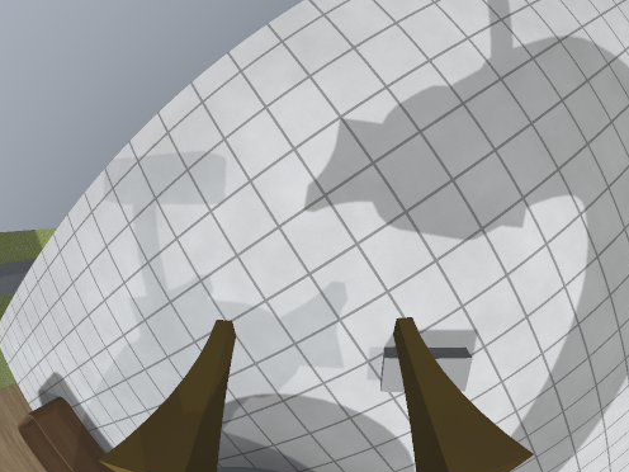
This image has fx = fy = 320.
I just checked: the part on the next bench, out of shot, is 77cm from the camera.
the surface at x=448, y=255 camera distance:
17cm.
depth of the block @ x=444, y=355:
17cm.
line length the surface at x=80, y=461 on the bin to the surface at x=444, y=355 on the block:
39cm.
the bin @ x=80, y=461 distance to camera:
22cm.
